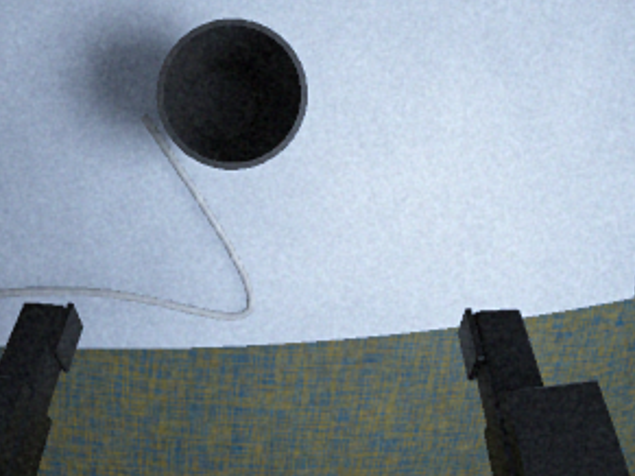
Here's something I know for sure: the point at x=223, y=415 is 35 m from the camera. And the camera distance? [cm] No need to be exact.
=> It looks closer to 35 cm, so I'd double-check that 35 m.
